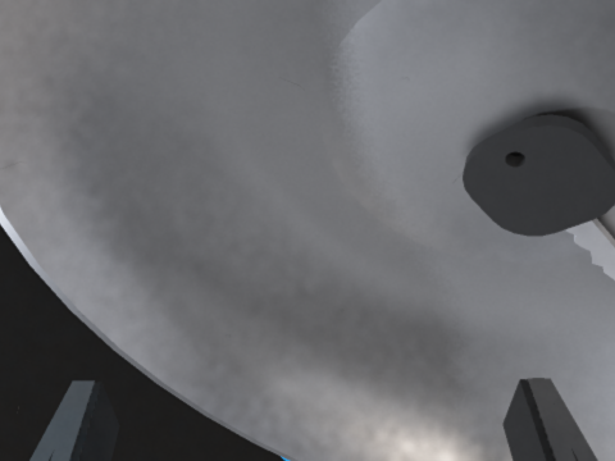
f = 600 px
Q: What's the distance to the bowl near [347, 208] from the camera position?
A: About 6.1 inches.
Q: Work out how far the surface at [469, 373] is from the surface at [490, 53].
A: Around 3.7 inches.
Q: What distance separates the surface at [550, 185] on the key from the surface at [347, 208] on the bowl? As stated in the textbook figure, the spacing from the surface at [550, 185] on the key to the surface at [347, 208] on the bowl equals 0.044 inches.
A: It looks closer to 2 inches, so I'd double-check that 0.044 inches.
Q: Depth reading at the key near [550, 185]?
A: I'd say 4.9 inches.
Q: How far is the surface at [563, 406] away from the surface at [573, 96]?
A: roughly 2.2 inches
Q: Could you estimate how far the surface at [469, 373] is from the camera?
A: Maybe 6.7 inches.
